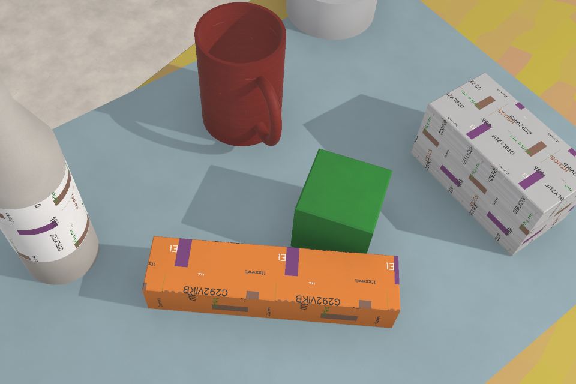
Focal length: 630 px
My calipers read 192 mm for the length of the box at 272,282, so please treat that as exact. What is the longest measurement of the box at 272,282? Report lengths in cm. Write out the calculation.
Physical size = 19.2 cm (as stated)
There's nothing to calculate: the length is 19.2 cm.
